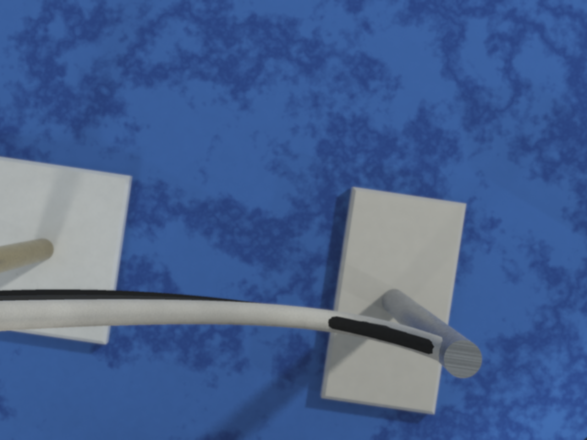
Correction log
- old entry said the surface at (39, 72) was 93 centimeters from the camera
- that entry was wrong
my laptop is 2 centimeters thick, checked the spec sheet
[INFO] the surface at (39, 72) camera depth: 69 centimeters
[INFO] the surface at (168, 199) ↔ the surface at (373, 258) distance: 13 centimeters
